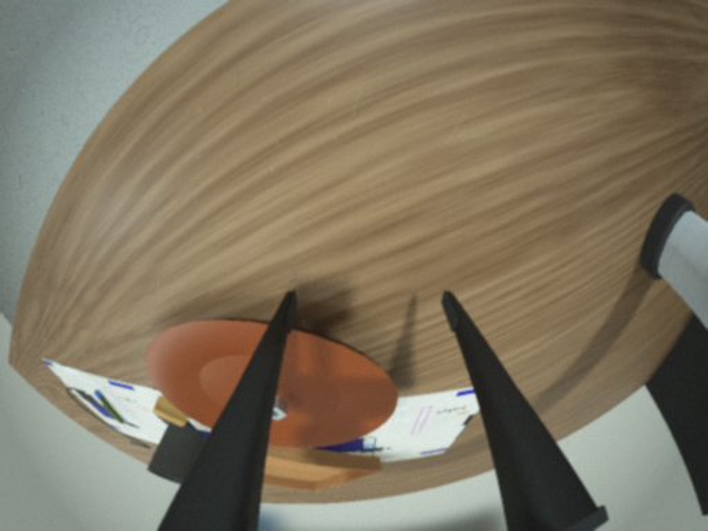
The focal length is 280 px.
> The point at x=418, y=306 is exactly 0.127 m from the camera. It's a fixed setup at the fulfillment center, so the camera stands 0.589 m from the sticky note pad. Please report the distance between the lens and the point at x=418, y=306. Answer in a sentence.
Measured from the camera, the point at x=418, y=306 is 0.127 m away.
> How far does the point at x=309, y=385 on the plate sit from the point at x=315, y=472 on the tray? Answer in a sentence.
Measured point to point, the point at x=315, y=472 on the tray and the point at x=309, y=385 on the plate are 0.246 m apart.
